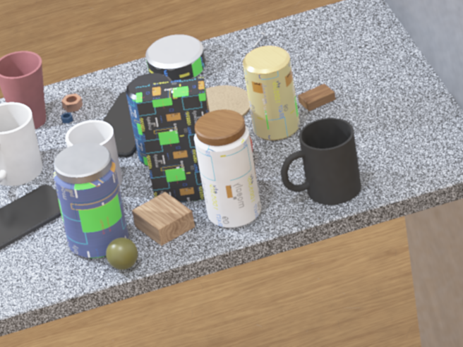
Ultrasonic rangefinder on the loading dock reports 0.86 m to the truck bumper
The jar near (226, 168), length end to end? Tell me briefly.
It's 0.16 m long.
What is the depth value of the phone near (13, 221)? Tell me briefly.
It's 3.98 m away.
